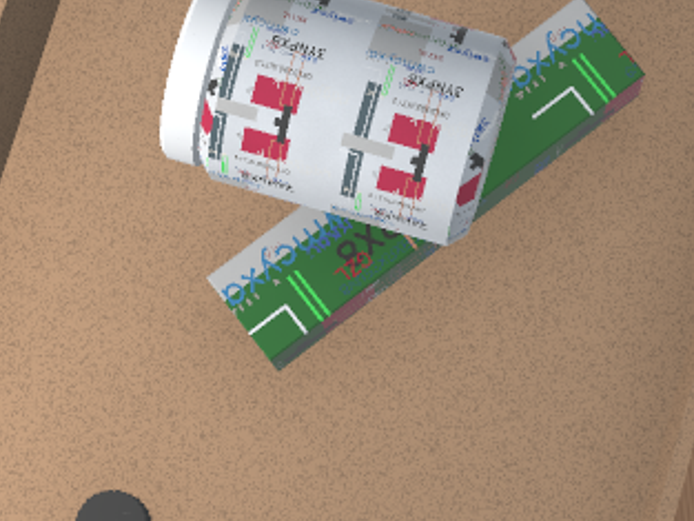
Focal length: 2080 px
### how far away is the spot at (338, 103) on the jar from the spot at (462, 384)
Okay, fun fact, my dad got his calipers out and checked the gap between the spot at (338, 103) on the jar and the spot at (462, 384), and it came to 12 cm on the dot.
You said it's 12 cm.

